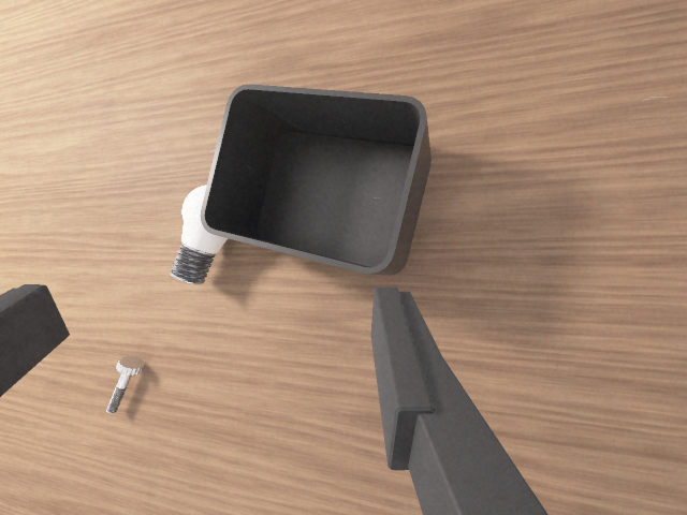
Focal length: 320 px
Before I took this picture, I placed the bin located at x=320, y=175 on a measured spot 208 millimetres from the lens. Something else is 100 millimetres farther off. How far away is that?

308 millimetres

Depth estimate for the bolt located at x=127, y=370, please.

about 230 millimetres

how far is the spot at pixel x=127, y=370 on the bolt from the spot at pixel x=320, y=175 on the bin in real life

about 196 millimetres

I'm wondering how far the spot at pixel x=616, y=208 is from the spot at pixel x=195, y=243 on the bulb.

about 234 millimetres

